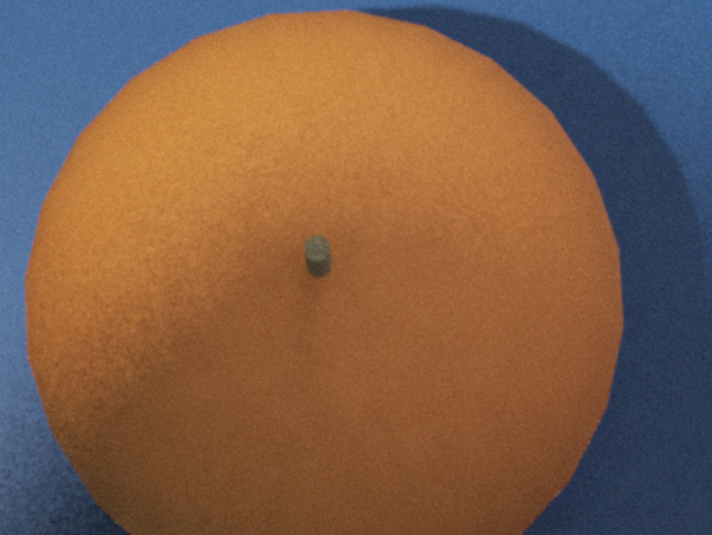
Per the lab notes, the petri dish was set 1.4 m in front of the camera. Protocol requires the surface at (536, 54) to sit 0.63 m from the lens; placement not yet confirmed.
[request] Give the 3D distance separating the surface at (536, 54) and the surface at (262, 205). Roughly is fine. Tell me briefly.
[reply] Somewhere around 0.07 m.
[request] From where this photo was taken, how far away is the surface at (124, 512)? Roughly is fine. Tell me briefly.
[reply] 0.48 m, roughly.
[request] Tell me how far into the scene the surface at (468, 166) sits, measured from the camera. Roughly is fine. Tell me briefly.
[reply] Maybe 0.47 m.
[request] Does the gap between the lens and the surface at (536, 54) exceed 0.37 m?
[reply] yes
